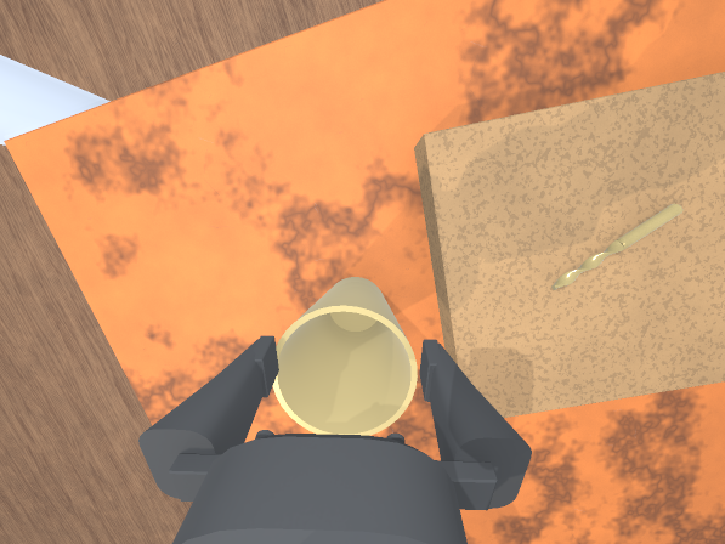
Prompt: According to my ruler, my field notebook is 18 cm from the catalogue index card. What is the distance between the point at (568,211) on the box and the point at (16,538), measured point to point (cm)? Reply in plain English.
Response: A straight line from the point at (568,211) on the box to the point at (16,538) would be 222.8 cm long.

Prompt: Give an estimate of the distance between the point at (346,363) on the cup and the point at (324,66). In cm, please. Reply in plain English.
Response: From the point at (346,363) on the cup to the point at (324,66) it is 21.8 cm.

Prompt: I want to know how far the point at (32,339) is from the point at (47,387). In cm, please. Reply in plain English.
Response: Straight-line distance, the point at (32,339) to the point at (47,387): 19.2 cm.

